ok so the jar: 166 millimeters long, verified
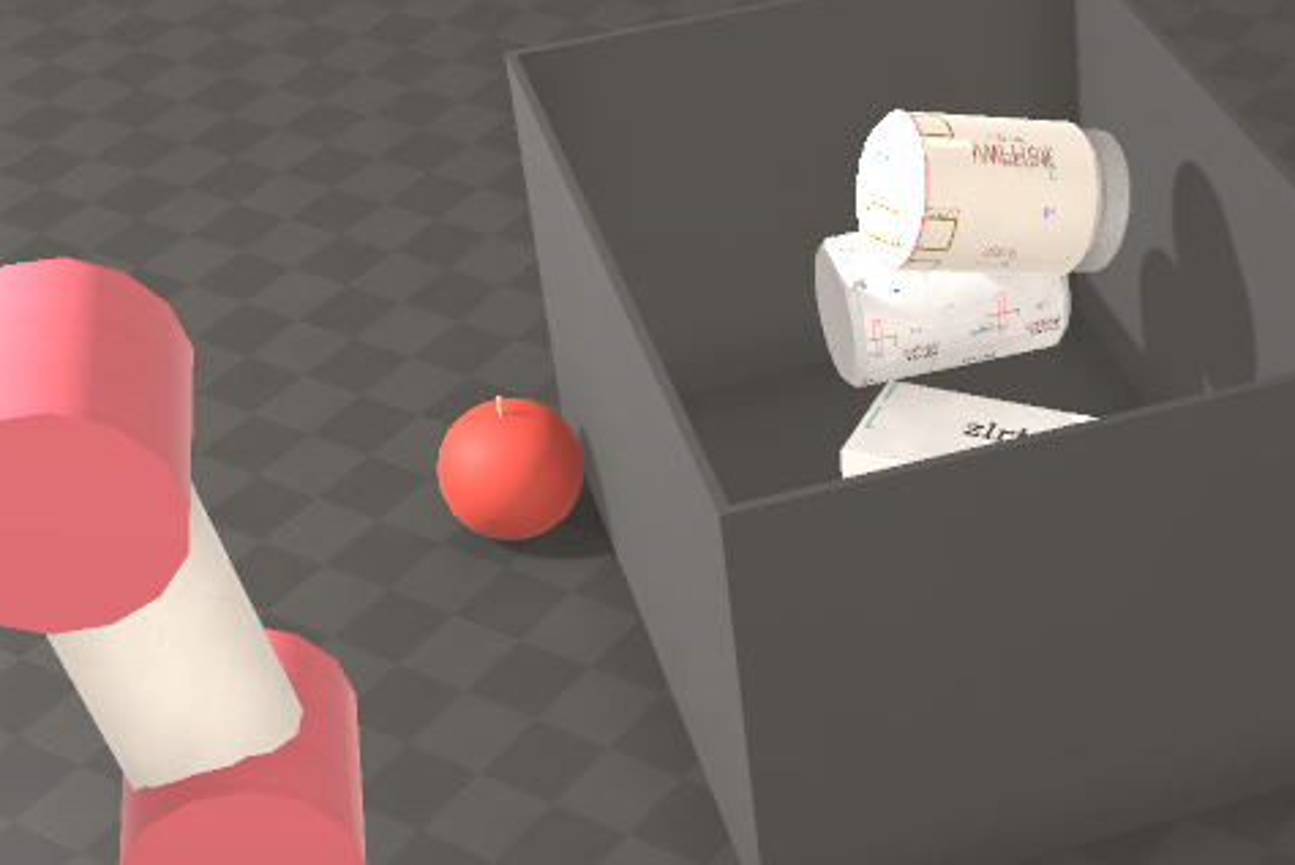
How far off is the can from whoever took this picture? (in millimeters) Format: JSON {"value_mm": 1618}
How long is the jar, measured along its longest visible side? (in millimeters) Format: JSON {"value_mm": 166}
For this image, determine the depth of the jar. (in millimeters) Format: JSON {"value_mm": 1526}
